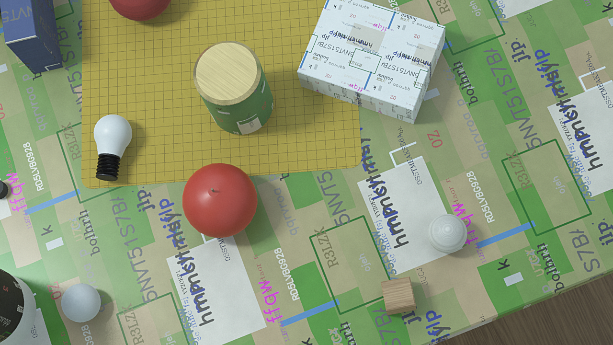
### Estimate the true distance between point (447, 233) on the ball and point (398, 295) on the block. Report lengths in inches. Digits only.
3

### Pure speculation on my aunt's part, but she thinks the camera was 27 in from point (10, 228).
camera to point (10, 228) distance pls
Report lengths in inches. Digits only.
50

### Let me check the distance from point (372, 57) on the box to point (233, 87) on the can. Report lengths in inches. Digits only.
7

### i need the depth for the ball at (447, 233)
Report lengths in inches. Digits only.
46

